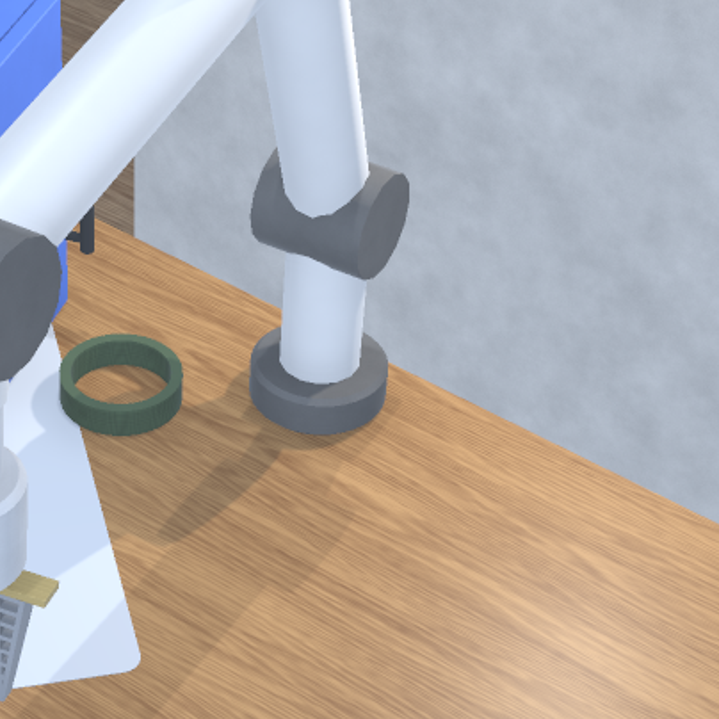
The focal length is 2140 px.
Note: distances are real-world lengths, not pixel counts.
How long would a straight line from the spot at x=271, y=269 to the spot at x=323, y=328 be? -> I get 556 millimeters.
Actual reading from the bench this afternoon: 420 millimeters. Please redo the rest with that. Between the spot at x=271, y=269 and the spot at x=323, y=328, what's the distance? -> I'll go with the given 420 millimeters.
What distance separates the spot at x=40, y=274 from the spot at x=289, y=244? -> Straight line: 341 millimeters.
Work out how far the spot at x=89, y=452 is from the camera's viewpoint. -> Depth: 1180 millimeters.
